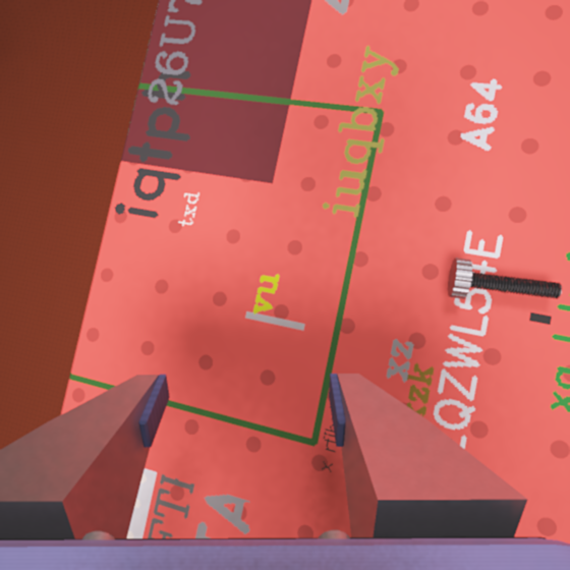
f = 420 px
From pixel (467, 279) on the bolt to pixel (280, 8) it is 0.14 meters.
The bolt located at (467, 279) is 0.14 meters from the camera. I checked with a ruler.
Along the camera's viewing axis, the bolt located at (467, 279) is 0.14 meters out.
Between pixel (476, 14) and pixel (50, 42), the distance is 1.37 meters.
